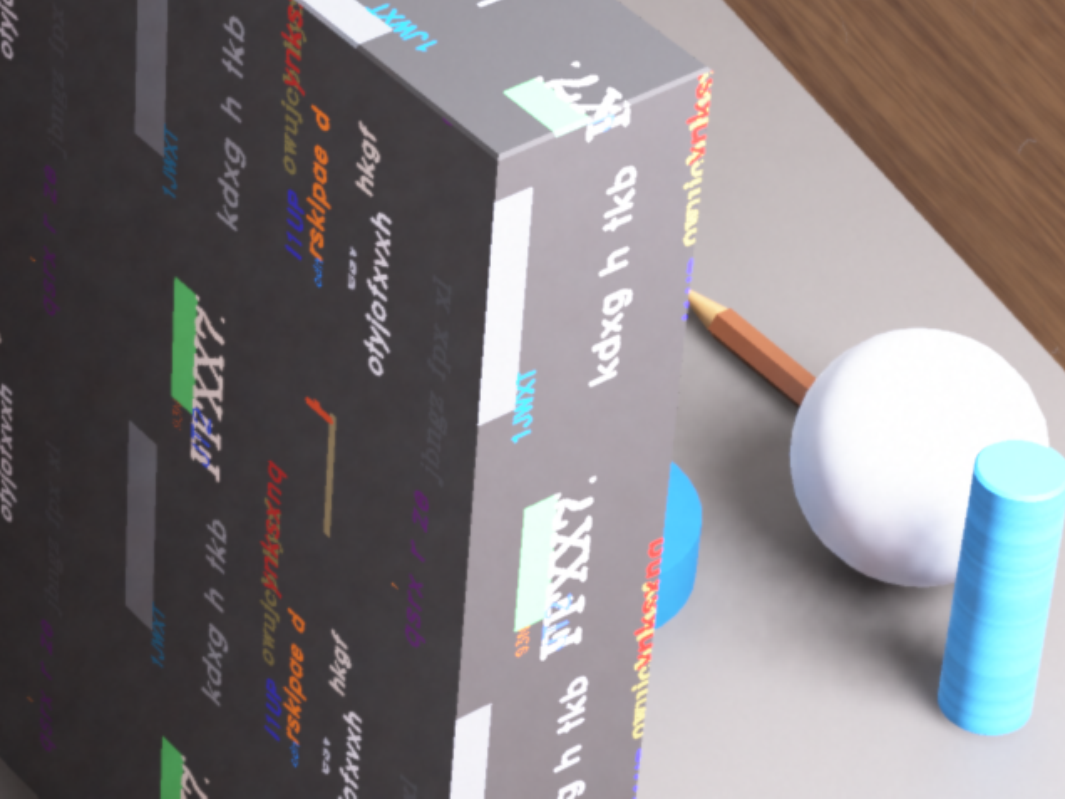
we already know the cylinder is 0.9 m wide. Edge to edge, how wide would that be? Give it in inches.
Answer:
0.9 m can't be right. It looks like about 0.9 inches.
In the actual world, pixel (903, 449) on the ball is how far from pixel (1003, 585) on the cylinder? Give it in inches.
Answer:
Roughly 2 inches
